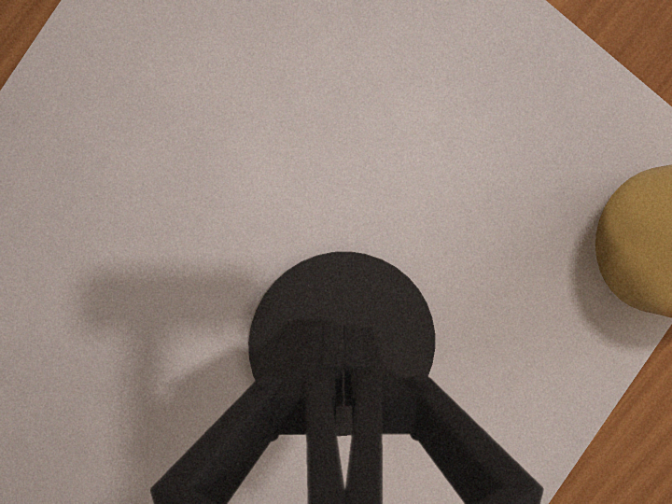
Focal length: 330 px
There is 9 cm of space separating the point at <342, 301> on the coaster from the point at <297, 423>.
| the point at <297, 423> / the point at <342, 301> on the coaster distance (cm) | 9 |
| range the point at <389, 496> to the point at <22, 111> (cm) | 30 |
